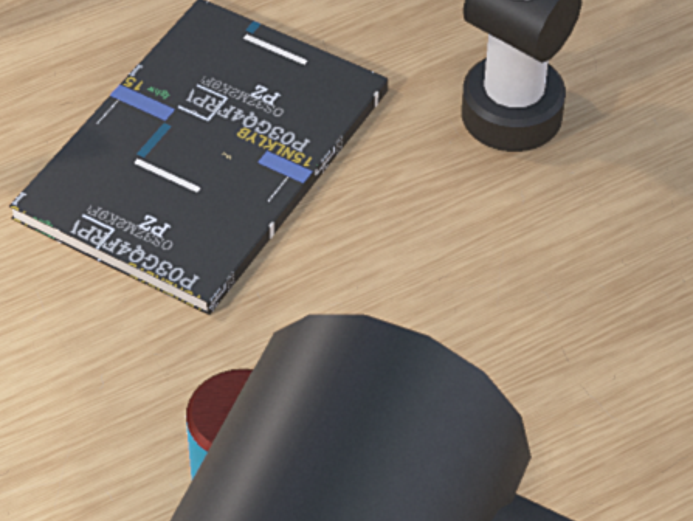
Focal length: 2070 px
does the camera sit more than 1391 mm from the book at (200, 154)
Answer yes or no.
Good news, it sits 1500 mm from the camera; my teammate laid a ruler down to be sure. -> Yes
